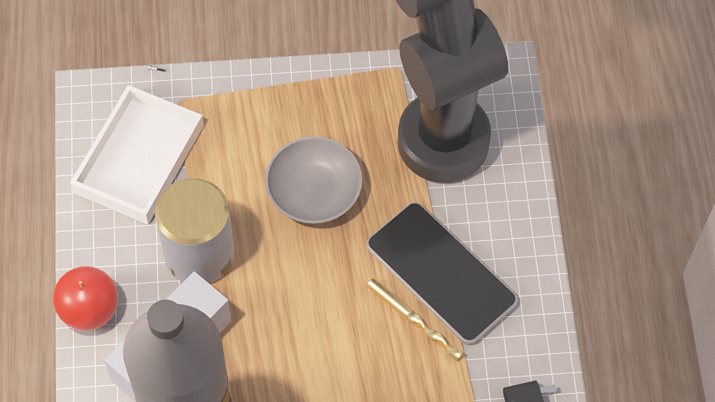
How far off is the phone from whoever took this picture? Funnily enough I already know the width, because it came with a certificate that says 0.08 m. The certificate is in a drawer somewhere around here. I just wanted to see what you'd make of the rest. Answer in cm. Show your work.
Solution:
Physical size ~ 8.0 cm (your figure)
Endpoints: (416, 297), (466, 247)
Apparent size = sqrt((466 - 416)**2 + (297 - 247)**2) = 71 px
Focal length ~ 1690 px
Distance from the camera = focal length * physical size / apparent size = 1690 * 8.0 / 71 = 190.4 cm
